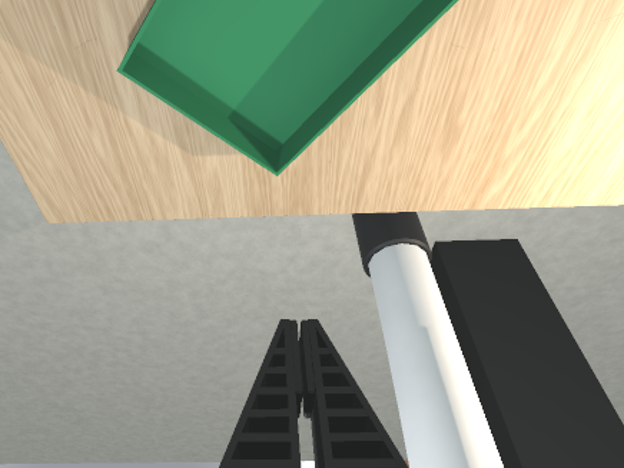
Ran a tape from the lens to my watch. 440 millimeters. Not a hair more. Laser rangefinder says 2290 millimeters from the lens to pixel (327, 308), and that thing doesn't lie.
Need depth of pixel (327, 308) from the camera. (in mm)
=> 2290 millimeters
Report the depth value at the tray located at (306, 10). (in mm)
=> around 373 millimeters
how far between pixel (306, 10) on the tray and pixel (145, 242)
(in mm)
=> around 1646 millimeters
